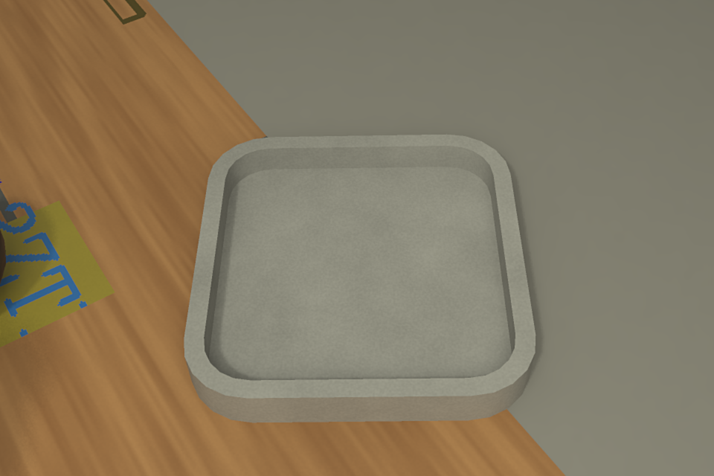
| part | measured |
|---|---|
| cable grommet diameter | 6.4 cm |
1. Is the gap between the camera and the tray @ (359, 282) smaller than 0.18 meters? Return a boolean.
False
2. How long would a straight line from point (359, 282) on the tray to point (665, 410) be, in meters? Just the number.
0.094
